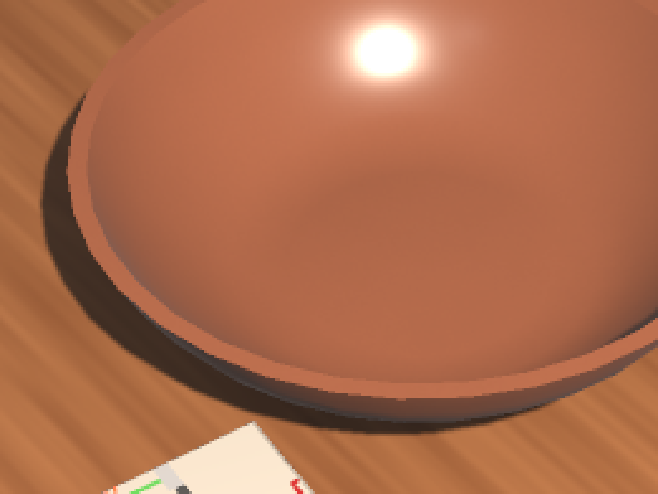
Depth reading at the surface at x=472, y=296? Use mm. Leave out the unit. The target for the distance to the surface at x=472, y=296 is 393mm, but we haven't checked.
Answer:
366
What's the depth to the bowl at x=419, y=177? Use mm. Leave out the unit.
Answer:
388
